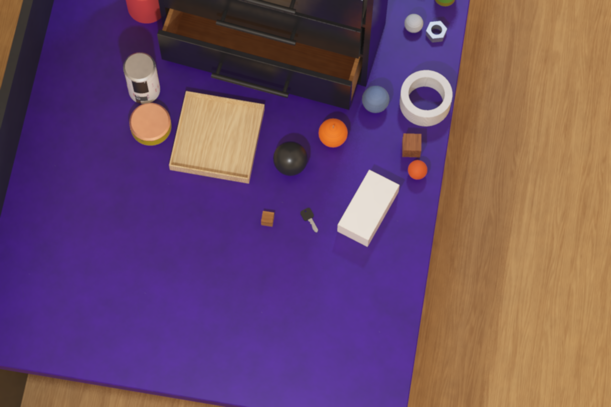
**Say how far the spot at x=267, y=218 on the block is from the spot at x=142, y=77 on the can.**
Roughly 1.3 feet.

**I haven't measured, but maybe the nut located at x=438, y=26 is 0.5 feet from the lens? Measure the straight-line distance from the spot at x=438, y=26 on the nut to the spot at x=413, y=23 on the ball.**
Roughly 0.2 feet.

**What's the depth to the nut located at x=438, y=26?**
Roughly 11.7 feet.

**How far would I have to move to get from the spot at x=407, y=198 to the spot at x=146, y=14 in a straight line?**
Roughly 2.2 feet.

